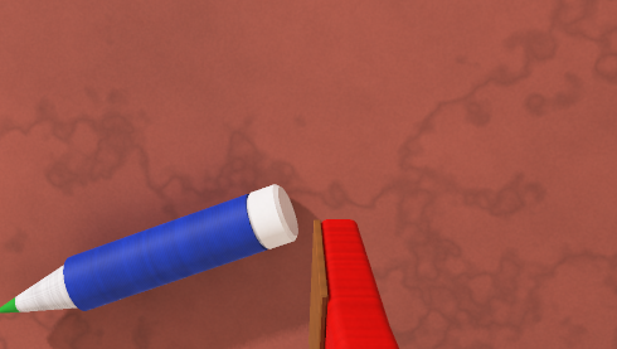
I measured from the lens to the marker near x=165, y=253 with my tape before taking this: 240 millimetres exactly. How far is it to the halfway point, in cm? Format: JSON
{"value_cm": 12}
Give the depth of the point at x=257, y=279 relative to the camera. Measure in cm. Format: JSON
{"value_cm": 25.5}
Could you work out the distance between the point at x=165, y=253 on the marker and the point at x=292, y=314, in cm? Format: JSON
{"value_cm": 4.1}
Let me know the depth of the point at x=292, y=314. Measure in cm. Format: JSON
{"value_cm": 25.6}
